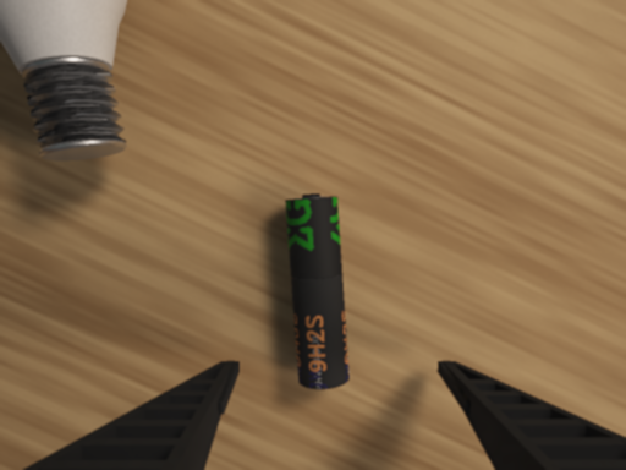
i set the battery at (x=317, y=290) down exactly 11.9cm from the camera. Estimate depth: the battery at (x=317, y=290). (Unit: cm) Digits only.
11.9

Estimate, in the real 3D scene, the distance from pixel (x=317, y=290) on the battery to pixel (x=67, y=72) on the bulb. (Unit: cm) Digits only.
7.7

